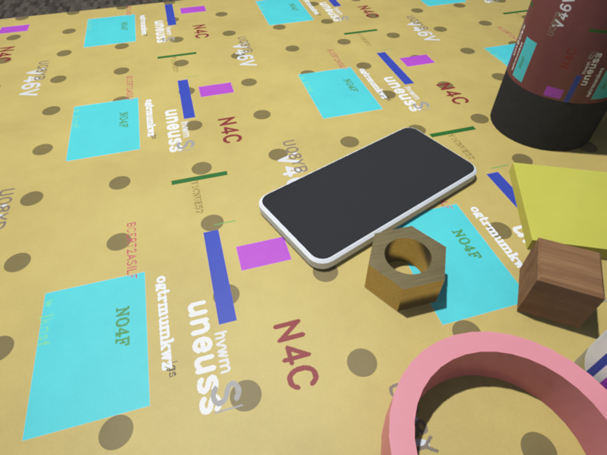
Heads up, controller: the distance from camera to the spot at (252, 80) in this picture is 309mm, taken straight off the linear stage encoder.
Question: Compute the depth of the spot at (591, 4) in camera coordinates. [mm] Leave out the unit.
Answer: 195

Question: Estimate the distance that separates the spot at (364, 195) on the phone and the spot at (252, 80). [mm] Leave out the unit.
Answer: 148

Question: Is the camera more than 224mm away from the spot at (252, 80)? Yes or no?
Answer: Yes

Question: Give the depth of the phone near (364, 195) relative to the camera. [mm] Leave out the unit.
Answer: 214

